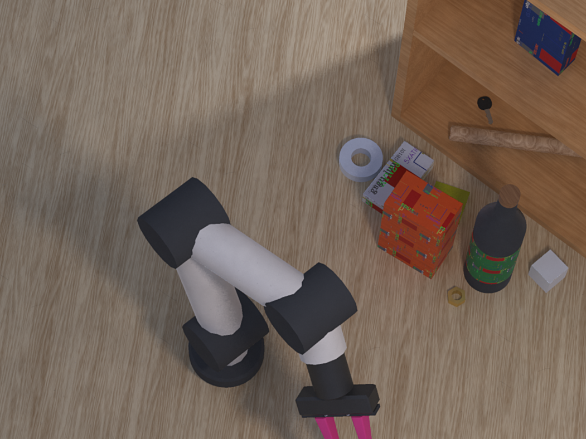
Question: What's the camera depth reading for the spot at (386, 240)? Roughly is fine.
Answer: around 3.1 meters

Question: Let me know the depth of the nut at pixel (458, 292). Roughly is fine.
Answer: around 3.1 meters

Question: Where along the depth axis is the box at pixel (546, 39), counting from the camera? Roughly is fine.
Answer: around 2.9 meters

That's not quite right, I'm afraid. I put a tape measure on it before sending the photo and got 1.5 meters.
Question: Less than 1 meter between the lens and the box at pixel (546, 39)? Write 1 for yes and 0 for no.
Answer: 0

